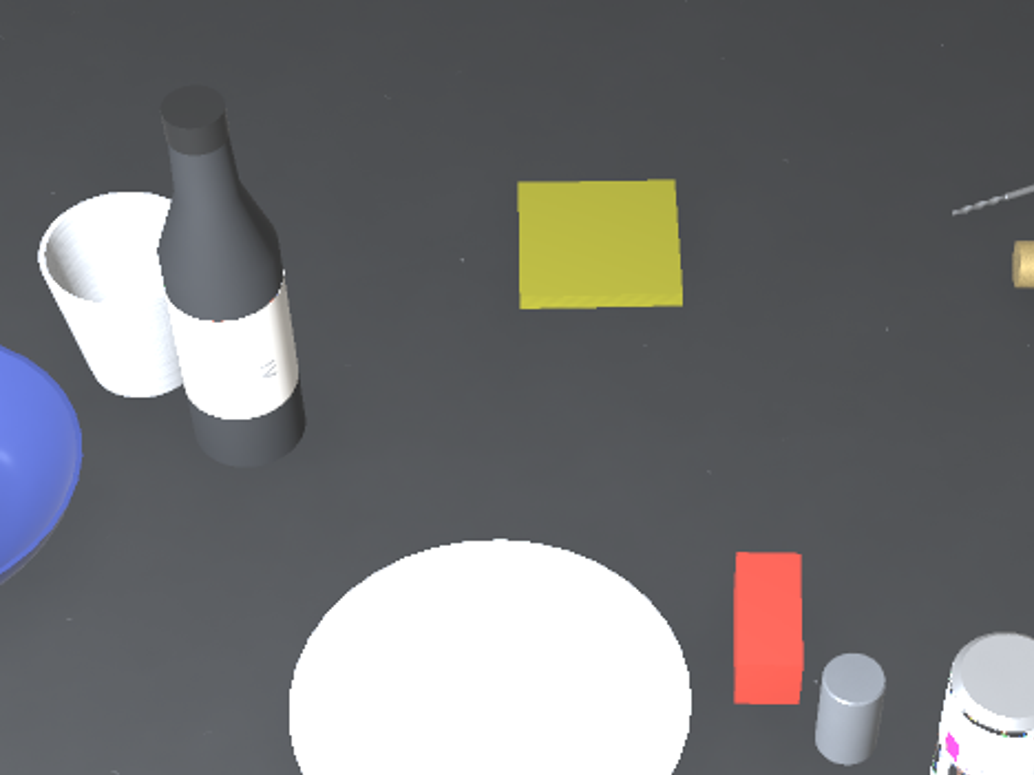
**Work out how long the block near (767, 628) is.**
77 mm

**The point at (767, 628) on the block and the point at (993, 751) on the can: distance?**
170 mm

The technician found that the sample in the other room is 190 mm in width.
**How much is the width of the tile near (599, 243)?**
91 mm

